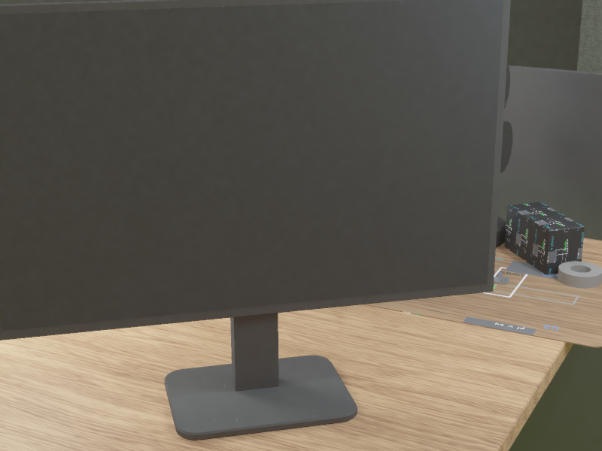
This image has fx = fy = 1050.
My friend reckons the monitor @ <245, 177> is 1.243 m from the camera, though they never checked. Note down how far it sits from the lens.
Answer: 1.209 m
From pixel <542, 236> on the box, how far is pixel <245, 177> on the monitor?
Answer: 0.663 m
